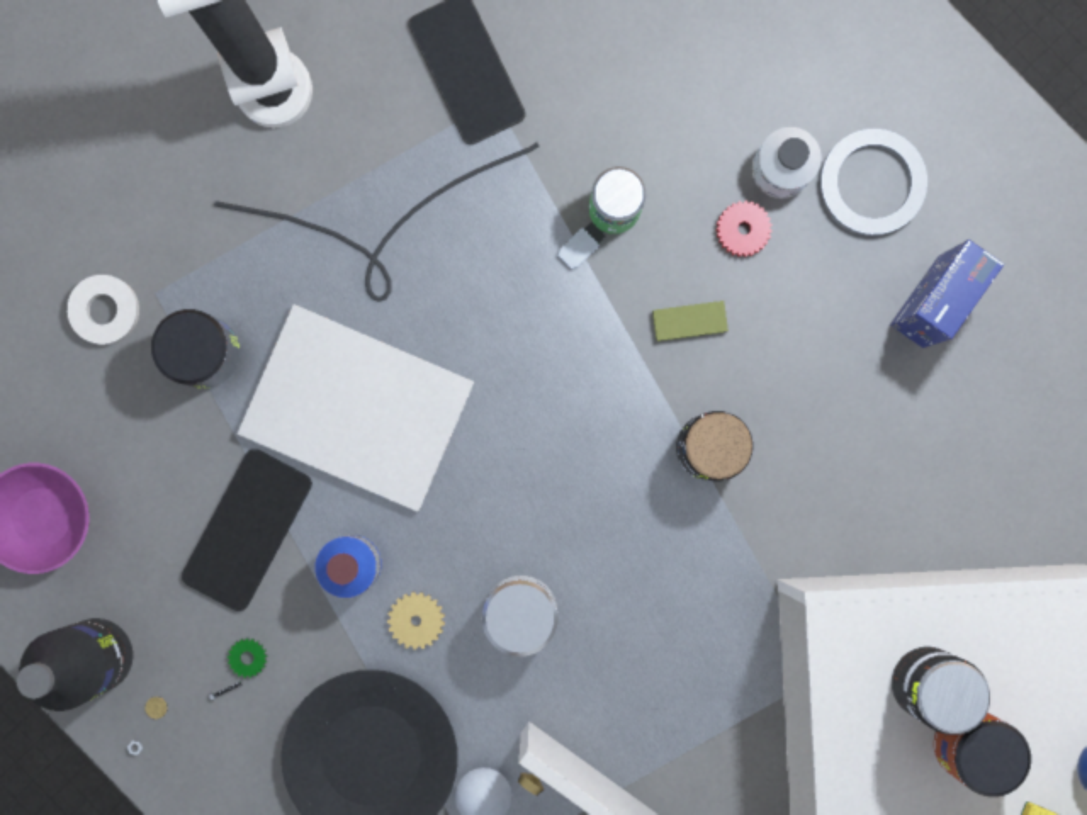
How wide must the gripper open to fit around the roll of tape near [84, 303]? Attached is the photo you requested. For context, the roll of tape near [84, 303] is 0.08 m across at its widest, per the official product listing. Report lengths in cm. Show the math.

True size ≈ 8.0 cm (from the question)
Answer: 8.0 cm
